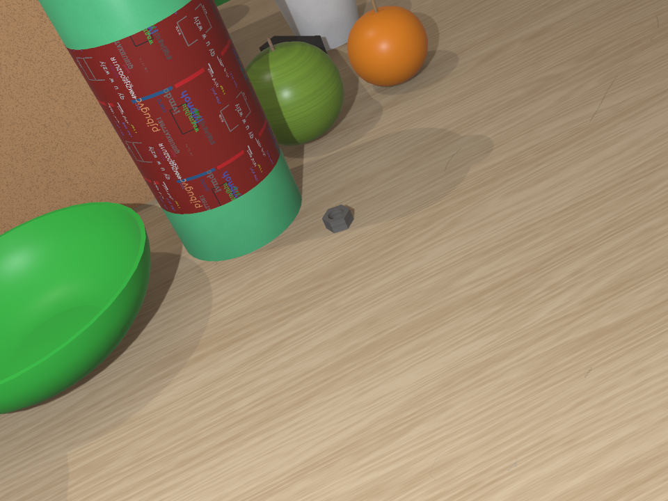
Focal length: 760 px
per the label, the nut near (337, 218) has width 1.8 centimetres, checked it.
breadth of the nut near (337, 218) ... 1.8 centimetres.
